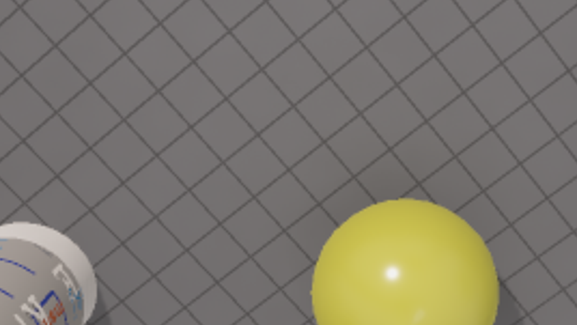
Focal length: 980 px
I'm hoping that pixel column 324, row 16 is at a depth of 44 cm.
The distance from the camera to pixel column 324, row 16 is 33.6 cm.
